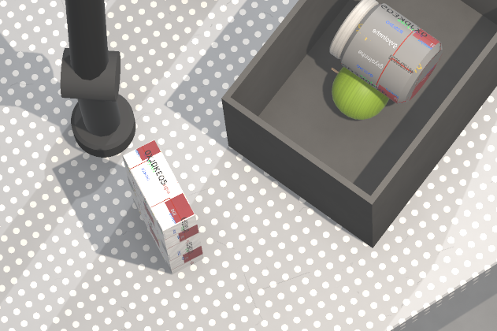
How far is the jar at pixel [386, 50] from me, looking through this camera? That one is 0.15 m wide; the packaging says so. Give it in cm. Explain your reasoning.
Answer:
True size = 15.0 cm (given)
Opposite edges: (344, 20), (427, 78)
Apparent size = √((427 - 344)² + (78 - 20)²) = 101 px
Focal length ≈ 3330 px
Depth = focal length × true size / apparent size = 3330 × 15.0 / 101 = 494.6 cm
